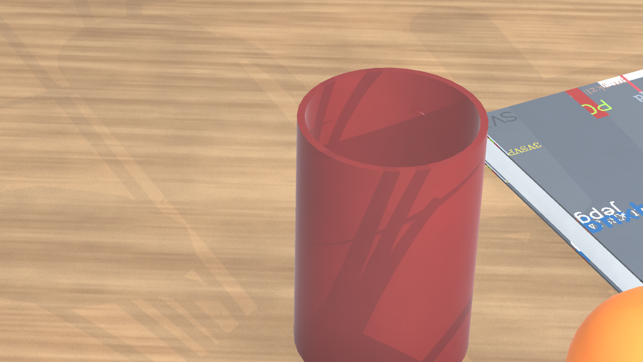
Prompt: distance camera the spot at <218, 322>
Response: 72.2 cm.

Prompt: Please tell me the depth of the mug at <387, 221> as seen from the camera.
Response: 63.9 cm.

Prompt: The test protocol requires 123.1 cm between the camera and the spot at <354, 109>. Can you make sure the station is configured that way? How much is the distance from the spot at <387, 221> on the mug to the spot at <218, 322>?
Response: 11.7 cm.

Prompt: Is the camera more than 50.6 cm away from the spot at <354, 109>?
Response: Yes.

